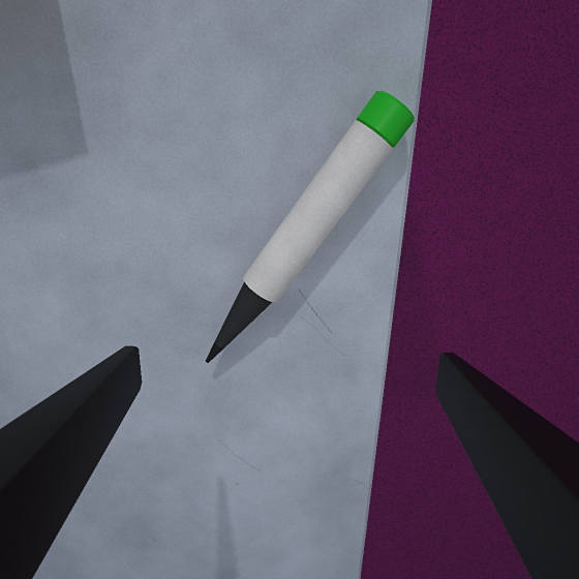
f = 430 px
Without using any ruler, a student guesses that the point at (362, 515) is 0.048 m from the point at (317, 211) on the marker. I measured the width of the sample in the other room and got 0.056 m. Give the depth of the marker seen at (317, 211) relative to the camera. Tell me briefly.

The camera is 0.164 m from the marker seen at (317, 211).

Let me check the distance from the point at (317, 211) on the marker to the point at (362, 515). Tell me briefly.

Straight line: 0.173 m.

